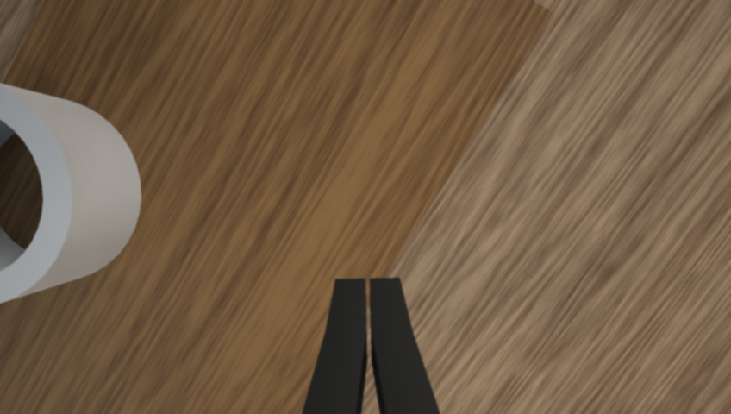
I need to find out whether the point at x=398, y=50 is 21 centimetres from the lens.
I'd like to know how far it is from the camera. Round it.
~20 centimetres
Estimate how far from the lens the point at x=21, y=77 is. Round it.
~22 centimetres
